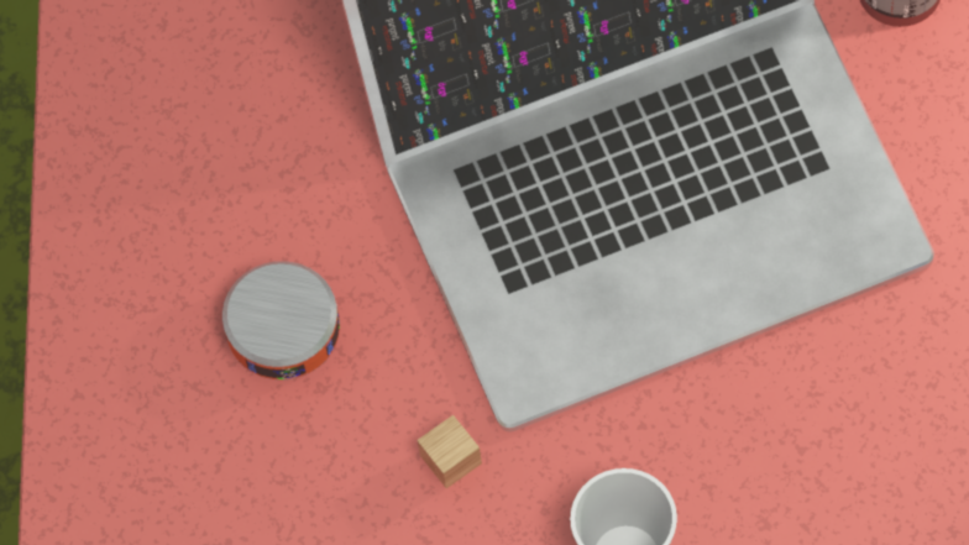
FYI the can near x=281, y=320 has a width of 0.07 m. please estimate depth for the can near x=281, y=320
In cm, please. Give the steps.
Actual size ≈ 7.0 cm (from the question)
Opposite edges: (227, 334), (336, 306)
Apparent size = √((336 - 227)² + (334 - 306)²) = 113 px
Focal length ≈ 4300 px
Depth = focal length × actual size / apparent size = 4300 × 7.0 / 113 = 266.4 cm
